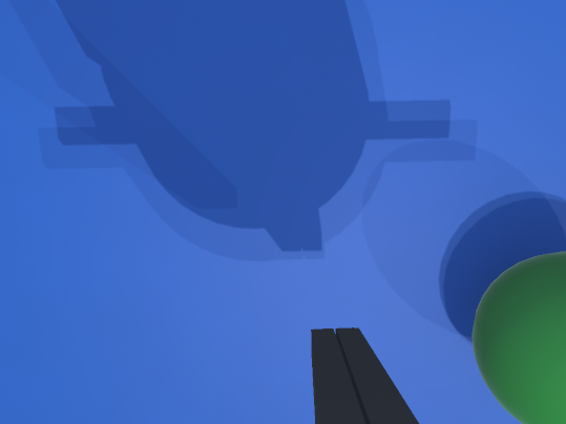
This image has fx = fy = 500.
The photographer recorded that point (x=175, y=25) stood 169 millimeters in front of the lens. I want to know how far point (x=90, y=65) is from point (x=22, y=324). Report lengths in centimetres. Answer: 10.6cm
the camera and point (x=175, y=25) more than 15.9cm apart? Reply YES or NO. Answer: YES
